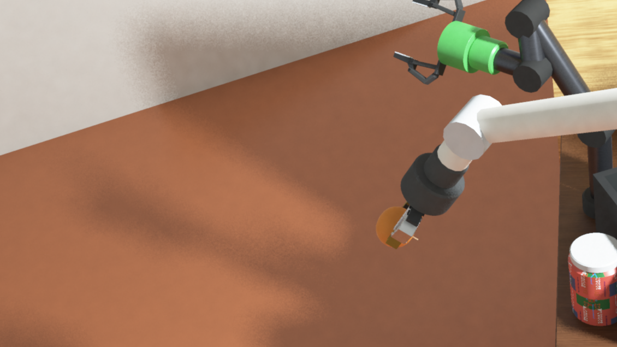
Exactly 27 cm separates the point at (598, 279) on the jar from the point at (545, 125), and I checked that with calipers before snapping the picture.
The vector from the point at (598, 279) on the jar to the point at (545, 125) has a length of 27 cm.
